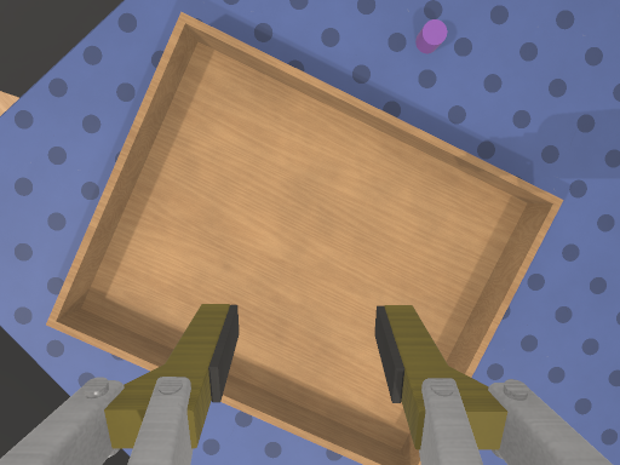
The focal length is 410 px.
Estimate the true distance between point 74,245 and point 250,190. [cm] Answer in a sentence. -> I get 14.9 cm.
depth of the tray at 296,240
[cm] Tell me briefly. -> Depth: 33.4 cm.
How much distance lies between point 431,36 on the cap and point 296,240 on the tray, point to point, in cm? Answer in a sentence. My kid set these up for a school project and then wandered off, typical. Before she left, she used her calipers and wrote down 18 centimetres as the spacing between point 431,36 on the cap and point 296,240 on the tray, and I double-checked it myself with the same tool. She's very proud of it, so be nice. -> I get 18 cm.
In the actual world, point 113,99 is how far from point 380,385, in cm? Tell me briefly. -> 30.9 cm
